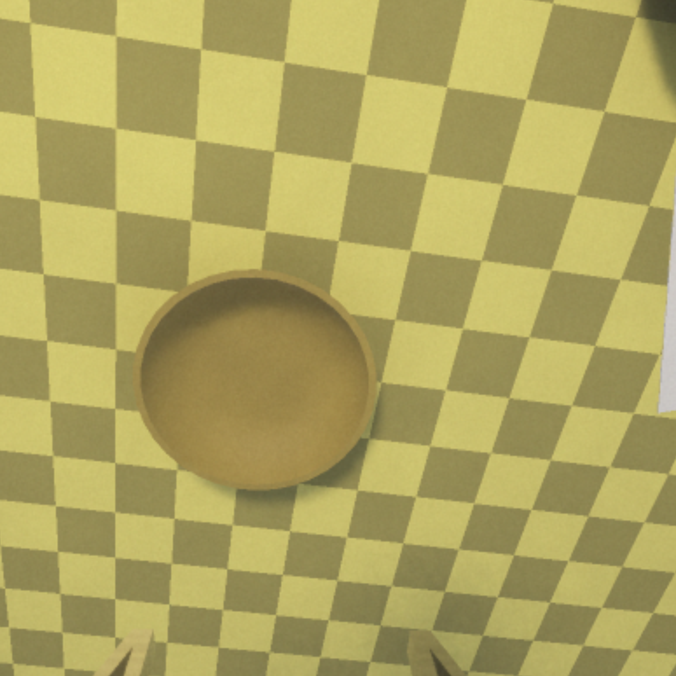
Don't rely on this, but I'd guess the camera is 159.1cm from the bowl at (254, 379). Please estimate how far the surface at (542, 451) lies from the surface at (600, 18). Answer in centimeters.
17.2cm
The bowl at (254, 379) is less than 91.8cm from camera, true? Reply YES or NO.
YES
